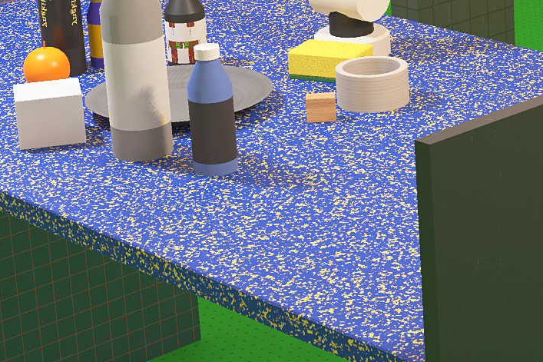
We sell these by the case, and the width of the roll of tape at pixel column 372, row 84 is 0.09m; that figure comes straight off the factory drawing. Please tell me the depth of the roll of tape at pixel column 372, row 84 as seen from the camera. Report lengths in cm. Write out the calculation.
Actual span ≈ 9.0 cm (given)
Edge pixels: (336, 86), (408, 82)
Span in pixels = √((408 − 336)² + (86 − 82)²) = 72 px
Focal length ≈ 2080 px
Distance from the camera = focal length × actual span / span in pixels = 2080 × 9.0 / 72 = 260.0 cm
